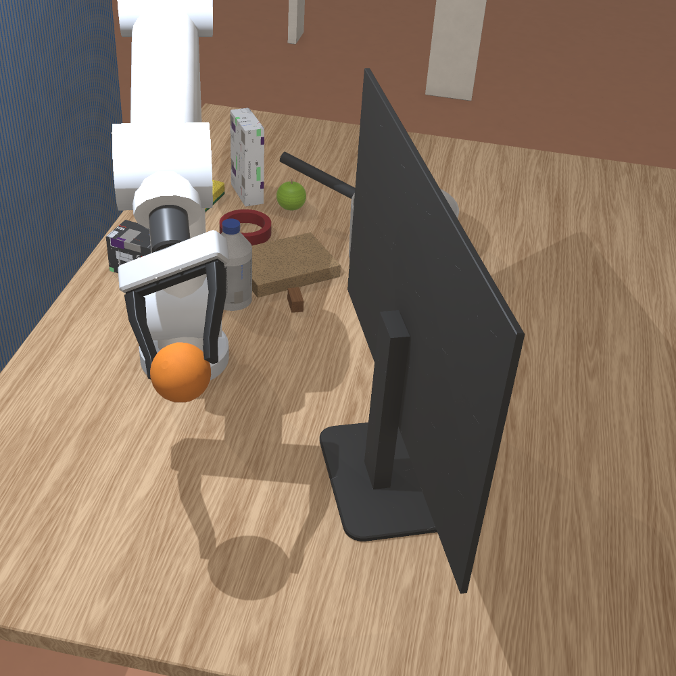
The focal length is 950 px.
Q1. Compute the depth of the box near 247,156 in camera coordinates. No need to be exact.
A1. 188 cm

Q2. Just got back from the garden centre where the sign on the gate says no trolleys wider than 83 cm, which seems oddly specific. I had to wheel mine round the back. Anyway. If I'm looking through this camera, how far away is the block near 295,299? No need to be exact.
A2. 166 cm

